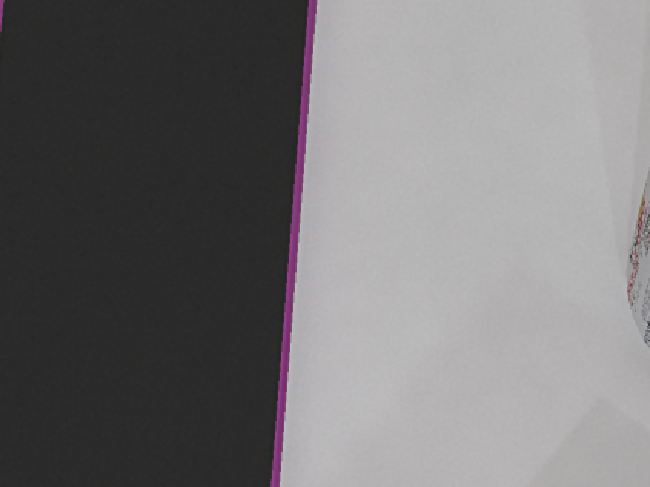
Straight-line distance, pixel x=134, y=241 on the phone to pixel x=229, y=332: 0.03 metres.
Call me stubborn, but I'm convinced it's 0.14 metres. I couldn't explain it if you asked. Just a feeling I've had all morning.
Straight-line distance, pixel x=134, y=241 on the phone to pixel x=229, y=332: 0.03 metres.
